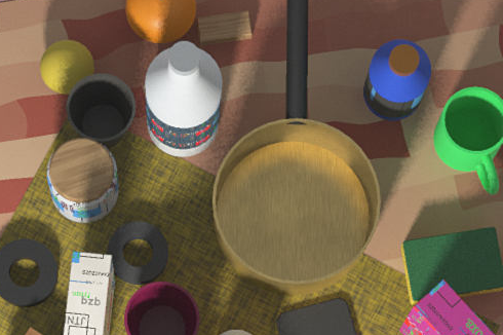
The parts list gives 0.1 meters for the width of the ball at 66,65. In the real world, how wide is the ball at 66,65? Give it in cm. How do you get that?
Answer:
Physical size ≈ 10.0 cm (from the question)
No estimate is needed, so the answer is 10.0 cm.
